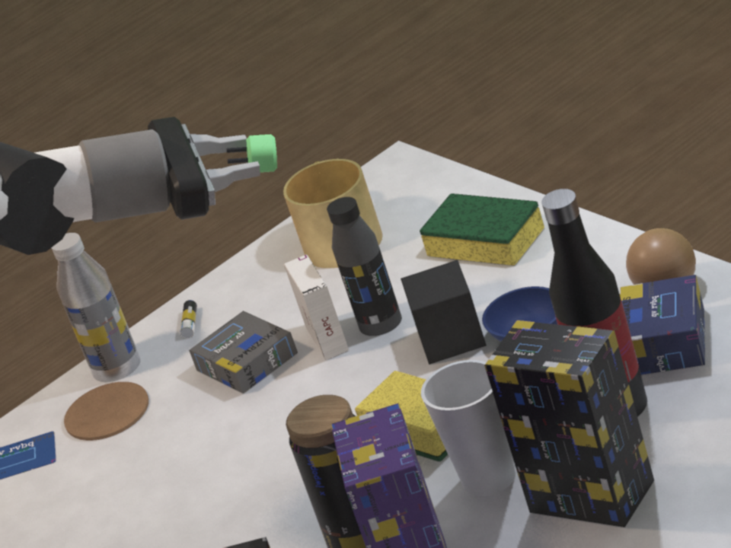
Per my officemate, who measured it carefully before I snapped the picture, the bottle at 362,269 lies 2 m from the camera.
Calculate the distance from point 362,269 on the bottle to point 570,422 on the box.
0.3 m
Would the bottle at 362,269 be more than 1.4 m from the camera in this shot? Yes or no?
yes
